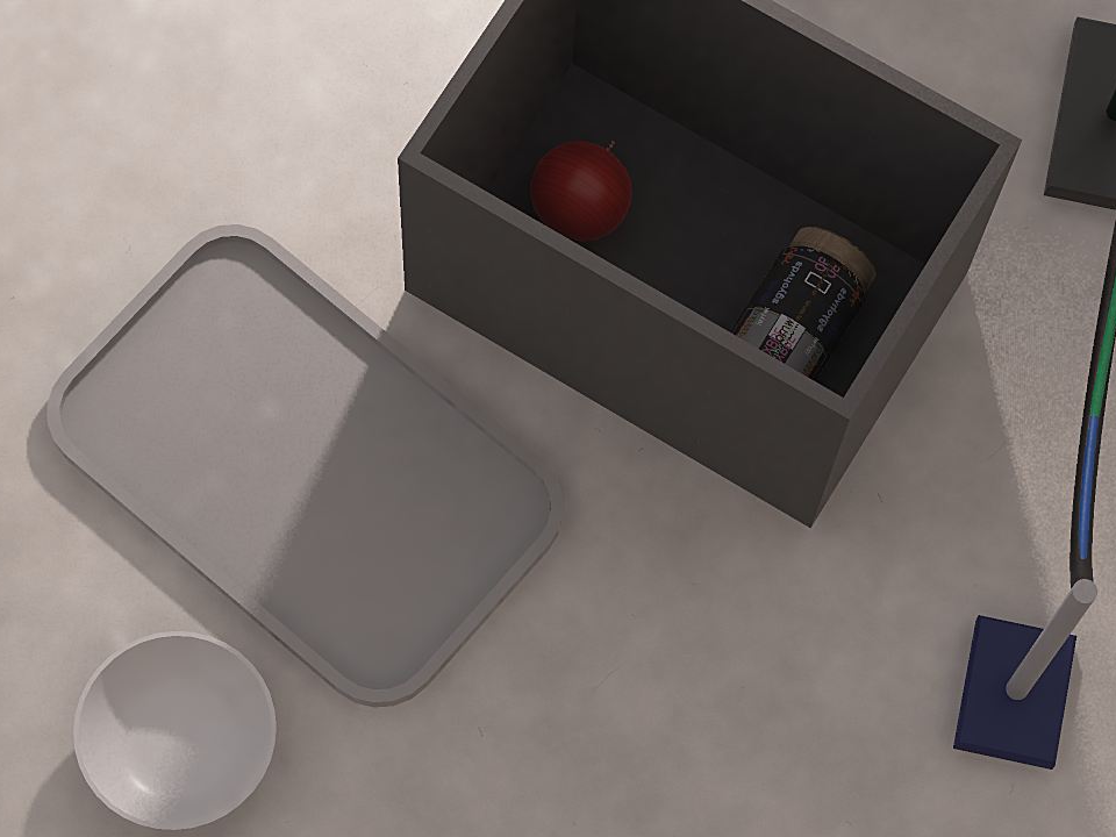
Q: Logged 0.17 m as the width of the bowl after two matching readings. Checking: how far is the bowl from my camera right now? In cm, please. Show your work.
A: Real size = 17.0 cm (from the question)
Edges: (103, 801), (246, 658)
Size in the image = sqrt((246 - 103)^2 + (801 - 658)^2) = 202 px
Focal length: about 3260 px
Depth = focal length * real size / size in the image = 3260 * 17.0 / 202 = 274.4 cm
